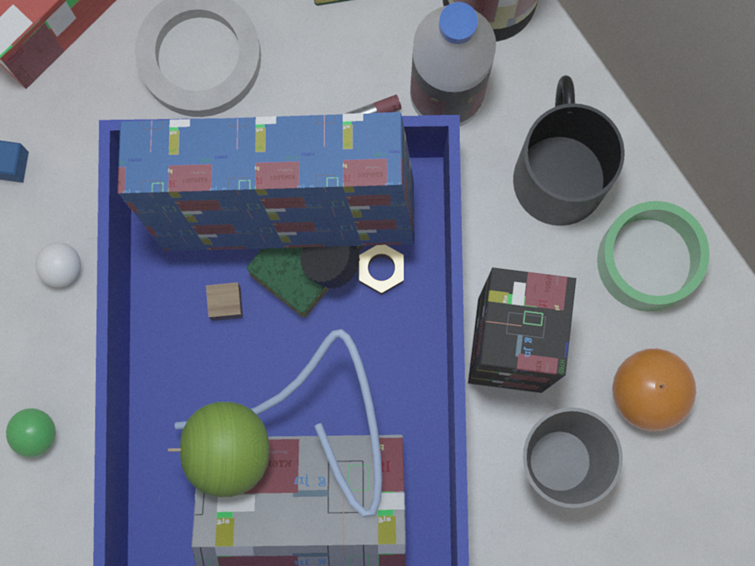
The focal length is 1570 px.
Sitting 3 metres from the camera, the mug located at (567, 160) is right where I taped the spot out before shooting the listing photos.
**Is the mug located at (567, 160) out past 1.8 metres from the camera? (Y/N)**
Y.

